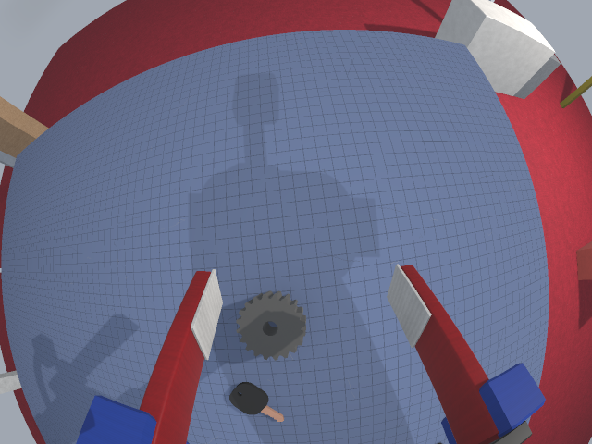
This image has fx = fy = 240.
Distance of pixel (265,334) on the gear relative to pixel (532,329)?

261 mm

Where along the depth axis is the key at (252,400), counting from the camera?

141 mm

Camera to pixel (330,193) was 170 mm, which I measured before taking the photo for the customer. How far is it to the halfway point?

85 mm

